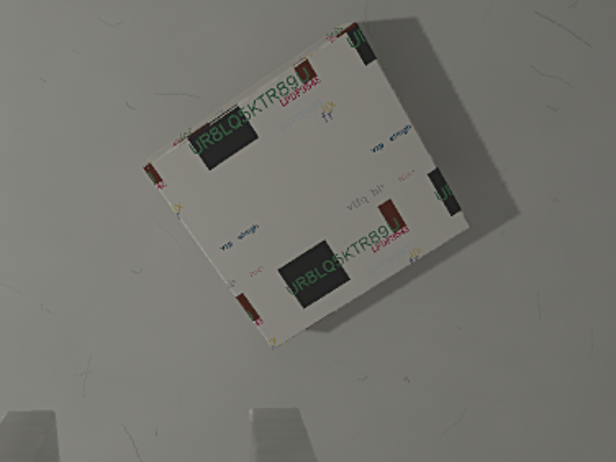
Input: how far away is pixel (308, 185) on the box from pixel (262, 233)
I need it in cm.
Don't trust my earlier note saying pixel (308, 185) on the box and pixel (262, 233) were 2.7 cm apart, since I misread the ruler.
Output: 2.5 cm
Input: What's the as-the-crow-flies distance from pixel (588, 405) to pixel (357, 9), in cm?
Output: 21.1 cm
